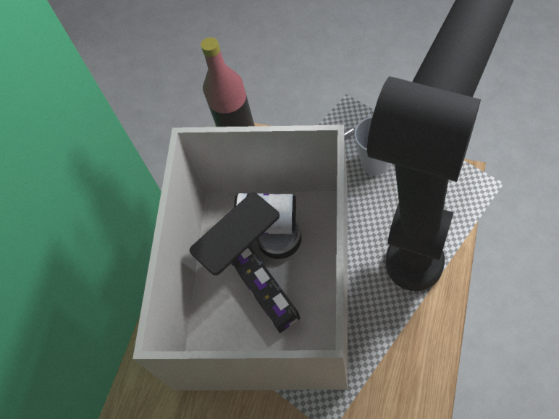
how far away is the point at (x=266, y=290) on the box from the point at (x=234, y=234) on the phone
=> I get 12.2 cm.
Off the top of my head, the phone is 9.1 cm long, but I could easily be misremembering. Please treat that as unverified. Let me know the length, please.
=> It comes to about 15.5 cm.
